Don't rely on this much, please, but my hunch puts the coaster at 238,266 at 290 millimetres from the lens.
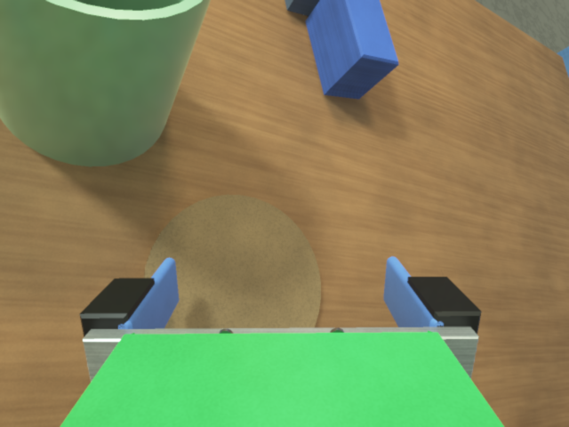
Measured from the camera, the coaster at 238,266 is 198 millimetres away.
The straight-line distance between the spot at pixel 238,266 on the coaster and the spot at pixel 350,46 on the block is 168 millimetres.
